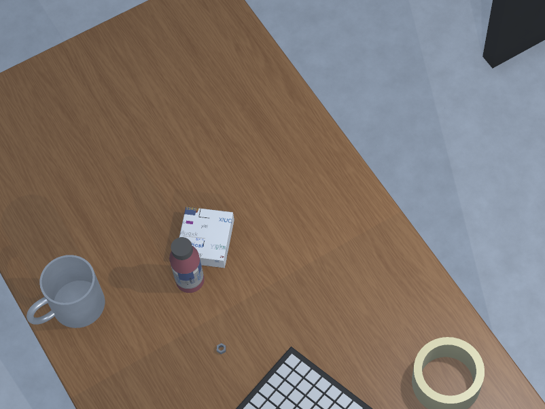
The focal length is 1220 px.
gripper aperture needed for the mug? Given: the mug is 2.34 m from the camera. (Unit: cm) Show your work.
Distance ~ 234.0 cm (from the question)
Endpoints: (41, 288), (102, 294)
Size in pixels = sqrt((102 - 41)**2 + (294 - 288)**2) = 61 px
Physical size = distance * size in pixels / focal length = 234.0 * 61 / 1220 = 11.7 cm
